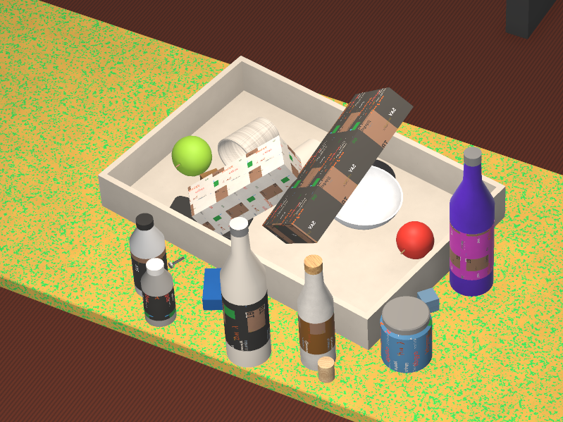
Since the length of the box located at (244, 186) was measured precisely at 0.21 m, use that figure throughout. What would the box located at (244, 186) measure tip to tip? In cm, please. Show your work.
True size ≈ 21.0 cm (given)
No estimate is needed, so the answer is 21.0 cm.
